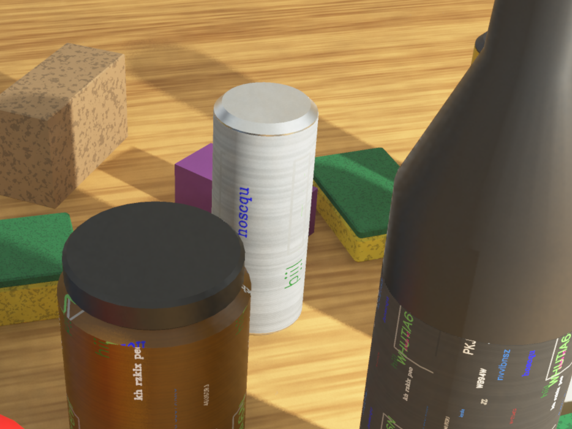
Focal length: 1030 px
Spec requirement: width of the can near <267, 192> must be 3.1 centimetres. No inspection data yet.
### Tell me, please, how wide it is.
5.1 centimetres

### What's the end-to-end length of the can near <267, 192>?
13.9 centimetres

